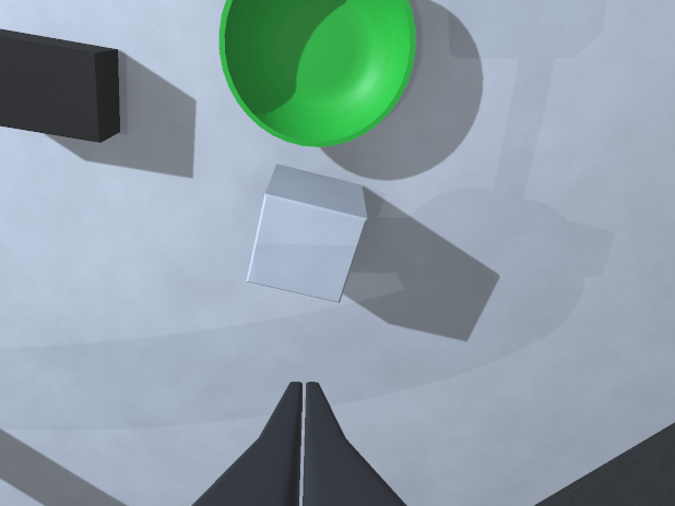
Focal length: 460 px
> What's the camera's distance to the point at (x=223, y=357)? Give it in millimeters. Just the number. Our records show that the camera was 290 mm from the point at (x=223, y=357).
290
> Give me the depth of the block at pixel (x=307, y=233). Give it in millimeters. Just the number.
200
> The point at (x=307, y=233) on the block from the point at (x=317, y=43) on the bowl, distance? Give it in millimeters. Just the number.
86
